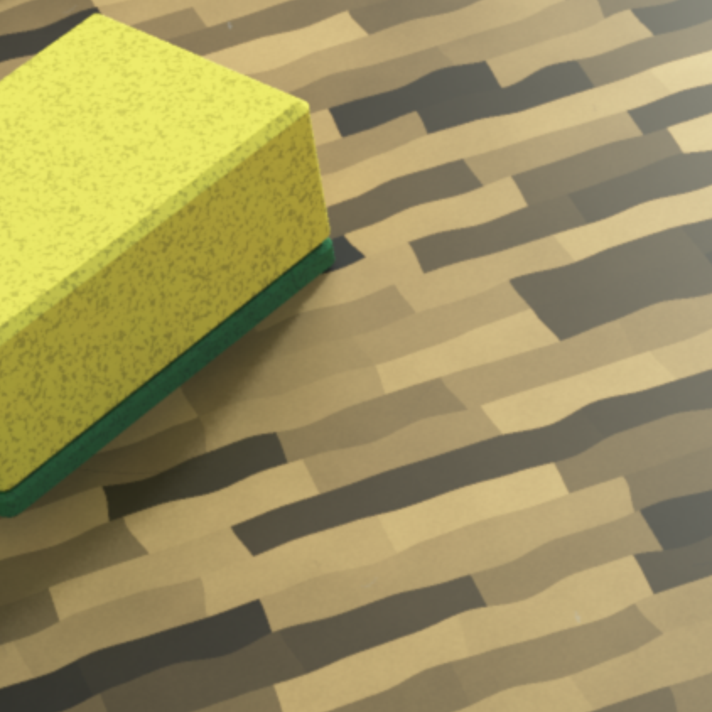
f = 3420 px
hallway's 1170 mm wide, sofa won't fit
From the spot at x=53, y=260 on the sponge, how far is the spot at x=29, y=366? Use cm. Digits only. 2.1
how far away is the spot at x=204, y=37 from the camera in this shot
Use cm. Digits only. 75.7
